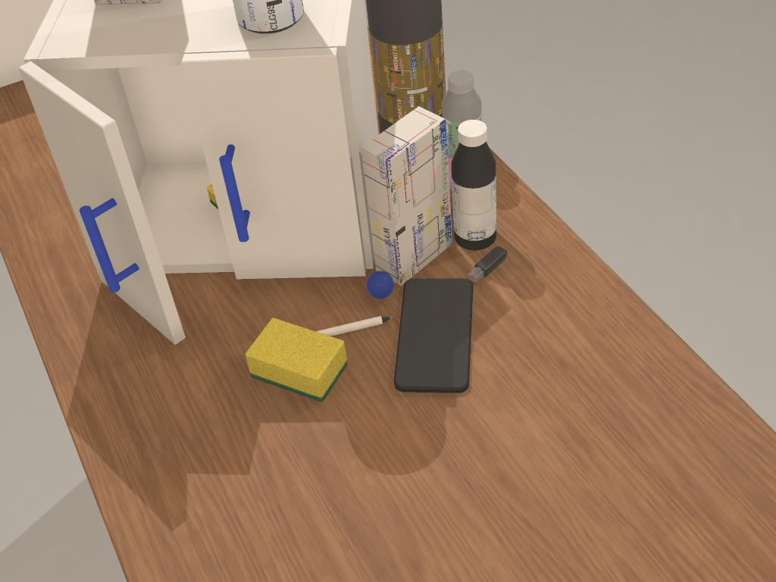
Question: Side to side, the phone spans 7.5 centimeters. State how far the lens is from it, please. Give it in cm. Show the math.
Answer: Actual span ≈ 7.5 cm (as stated)
Edge pixels: (399, 334), (471, 337)
Span in the image = √((471 − 399)² + (337 − 334)²) = 72 px
Focal length ≈ 1060 px
Depth = focal length × actual span / span in the image = 1060 × 7.5 / 72 = 110.4 cm
